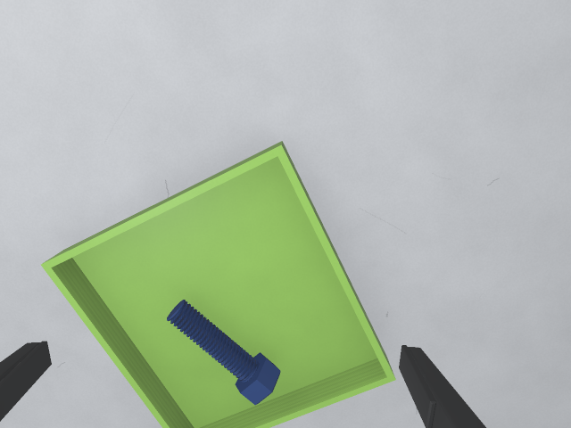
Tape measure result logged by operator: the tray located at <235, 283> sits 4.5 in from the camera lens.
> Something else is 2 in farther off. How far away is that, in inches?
6.5 in.
